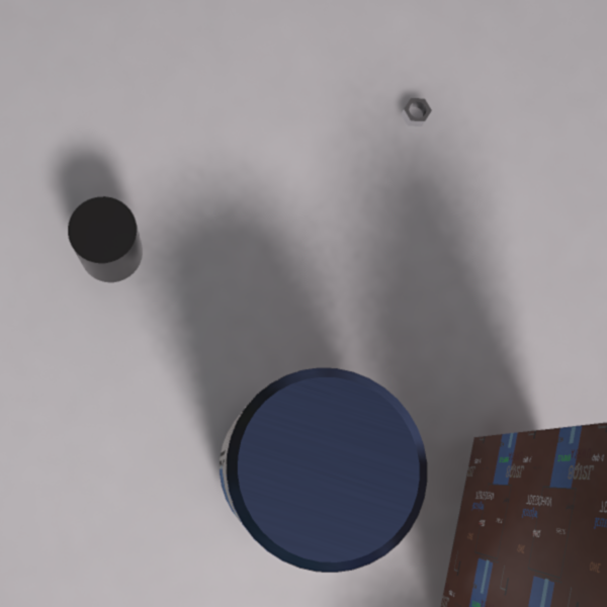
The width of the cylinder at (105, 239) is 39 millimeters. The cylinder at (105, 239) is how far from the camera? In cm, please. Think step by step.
Actual size ≈ 3.9 cm (as stated)
Edges: (74, 250), (137, 229)
Size in the image = √((137 - 74)² + (250 - 229)²) = 66 px
Focal length ≈ 850 px
Depth = focal length × actual size / size in the image = 850 × 3.9 / 66 = 50.2 cm
